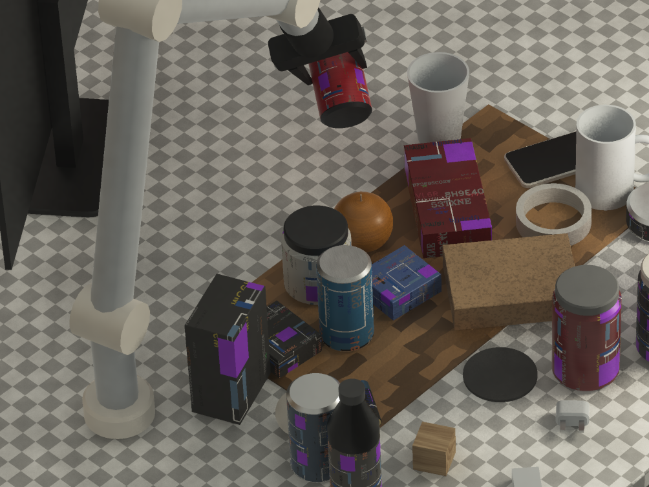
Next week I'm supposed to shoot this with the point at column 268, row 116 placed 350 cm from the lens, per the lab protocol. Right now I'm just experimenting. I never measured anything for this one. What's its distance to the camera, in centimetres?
473 cm.

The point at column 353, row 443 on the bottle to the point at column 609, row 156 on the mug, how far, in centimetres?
61 cm.

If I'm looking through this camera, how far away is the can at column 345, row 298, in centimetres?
433 cm.

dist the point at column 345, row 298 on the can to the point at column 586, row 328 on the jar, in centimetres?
29 cm.

